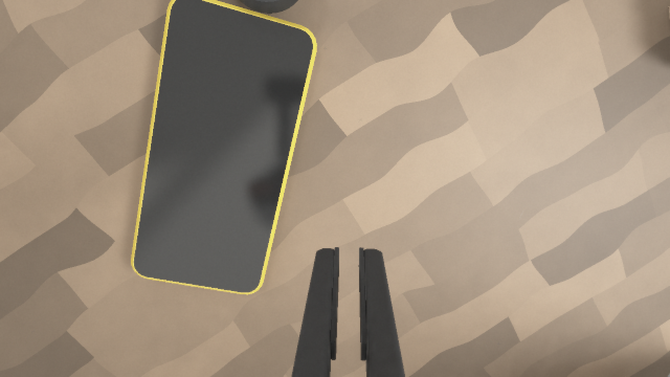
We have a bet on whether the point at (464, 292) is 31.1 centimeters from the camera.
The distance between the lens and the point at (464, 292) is 23.7 centimeters.
